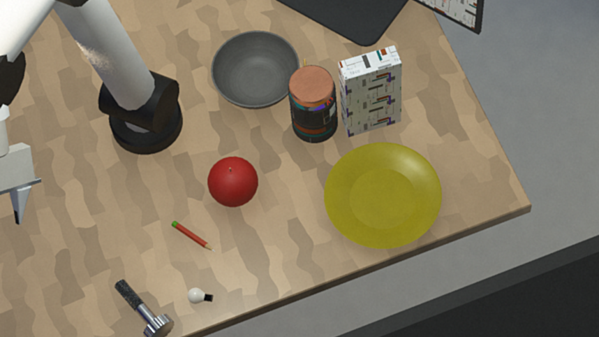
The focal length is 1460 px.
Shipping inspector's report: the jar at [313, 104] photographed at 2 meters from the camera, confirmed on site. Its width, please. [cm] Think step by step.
Depth ~ 200.0 cm, as given
Edges: (289, 106), (335, 102)
Apparent size = sqrt((335 - 289)**2 + (106 - 102)**2) = 46 px
Actual size = depth * apparent size / focal length = 200.0 * 46 / 1460 = 6.3 cm
